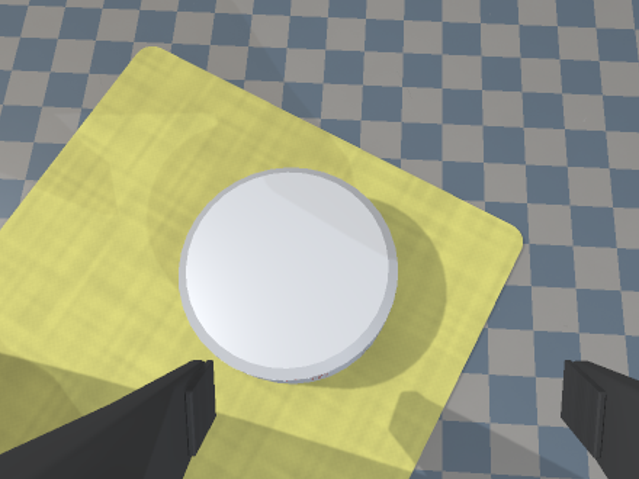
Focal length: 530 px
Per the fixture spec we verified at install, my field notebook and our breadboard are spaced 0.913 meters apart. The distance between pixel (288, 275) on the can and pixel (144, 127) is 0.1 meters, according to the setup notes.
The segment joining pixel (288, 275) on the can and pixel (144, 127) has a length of 0.1 meters.
